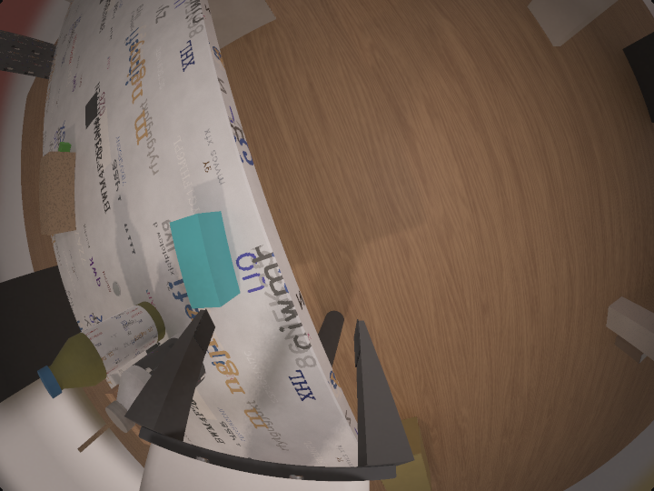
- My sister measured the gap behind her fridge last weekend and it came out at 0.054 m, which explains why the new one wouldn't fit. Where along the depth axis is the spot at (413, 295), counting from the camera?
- 1.062 m
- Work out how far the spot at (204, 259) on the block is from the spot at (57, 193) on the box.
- 0.349 m
